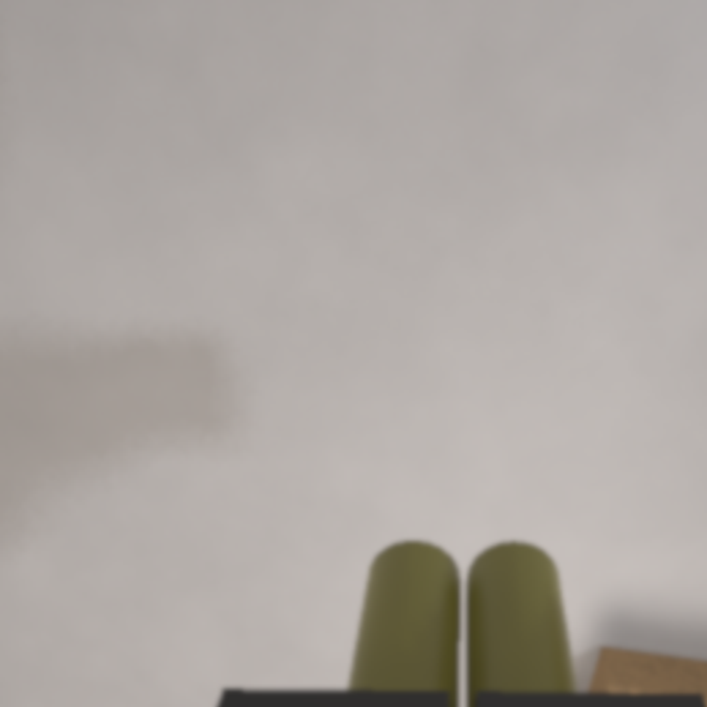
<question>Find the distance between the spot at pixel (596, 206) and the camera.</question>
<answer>254 millimeters</answer>
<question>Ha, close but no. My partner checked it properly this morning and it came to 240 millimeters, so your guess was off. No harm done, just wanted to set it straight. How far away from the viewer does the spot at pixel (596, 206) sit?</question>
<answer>240 millimeters</answer>
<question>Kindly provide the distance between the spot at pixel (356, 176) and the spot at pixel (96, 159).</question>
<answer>68 millimeters</answer>
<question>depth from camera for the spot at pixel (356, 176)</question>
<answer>246 millimeters</answer>
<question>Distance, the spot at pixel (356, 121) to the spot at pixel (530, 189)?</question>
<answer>48 millimeters</answer>
